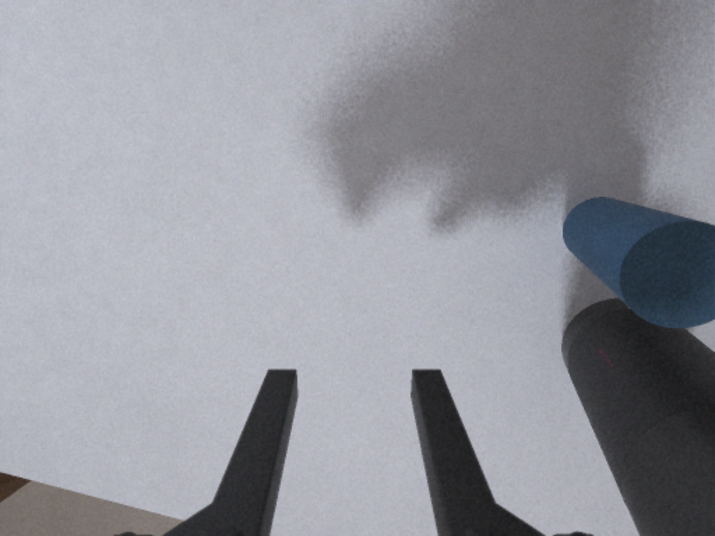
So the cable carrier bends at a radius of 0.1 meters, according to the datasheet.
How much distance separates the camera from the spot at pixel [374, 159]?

Approx. 0.205 meters.

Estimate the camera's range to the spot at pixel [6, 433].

Approx. 0.326 meters.

